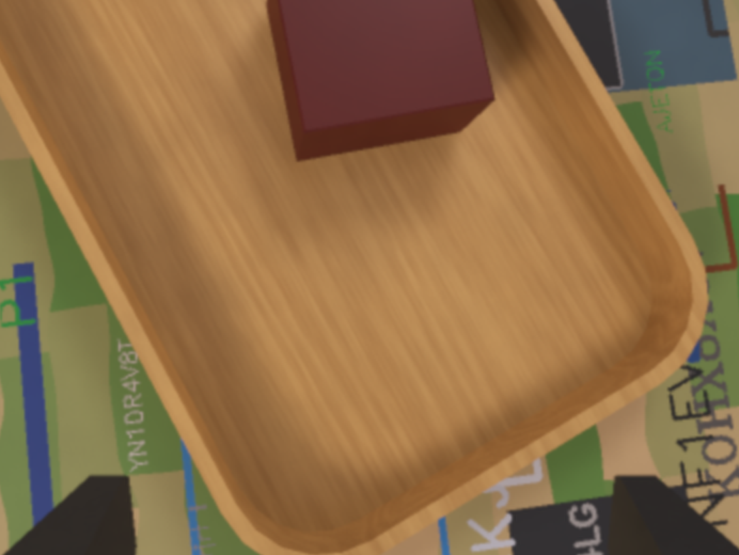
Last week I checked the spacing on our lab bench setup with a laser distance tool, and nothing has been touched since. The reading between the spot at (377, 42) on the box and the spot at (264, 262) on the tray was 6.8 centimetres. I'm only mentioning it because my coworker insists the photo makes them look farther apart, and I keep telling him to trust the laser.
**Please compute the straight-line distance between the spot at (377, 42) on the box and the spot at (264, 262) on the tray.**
6.8 centimetres.

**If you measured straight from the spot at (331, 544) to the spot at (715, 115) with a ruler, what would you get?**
16.2 centimetres.

